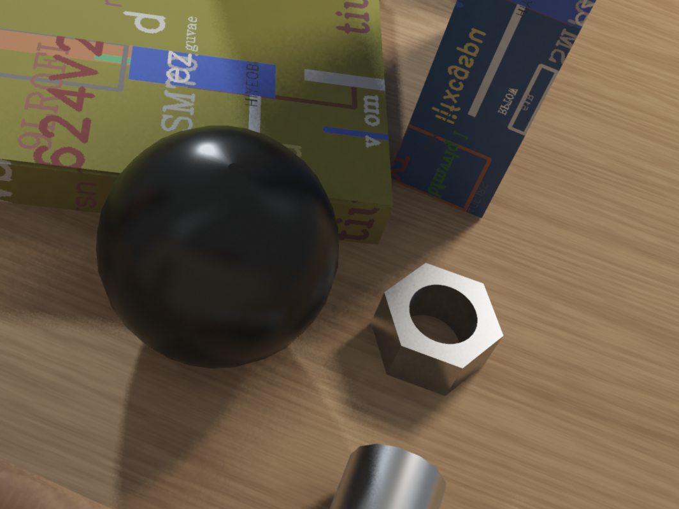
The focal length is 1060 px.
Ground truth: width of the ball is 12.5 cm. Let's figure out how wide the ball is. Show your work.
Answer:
Real size = 12.5 cm (from the question)
So the width is 12.5 cm.
